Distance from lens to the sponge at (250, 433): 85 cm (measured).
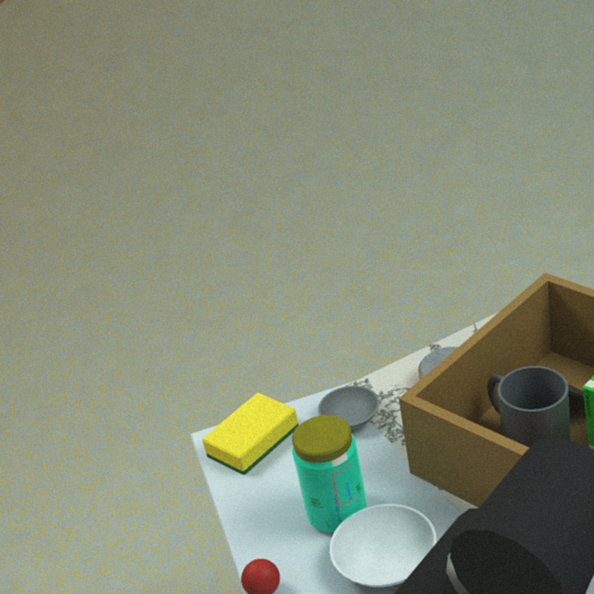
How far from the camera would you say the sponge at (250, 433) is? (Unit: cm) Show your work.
Distance from the camera ≈ 85.0 cm (from the question)
So the depth is 85.0 cm.
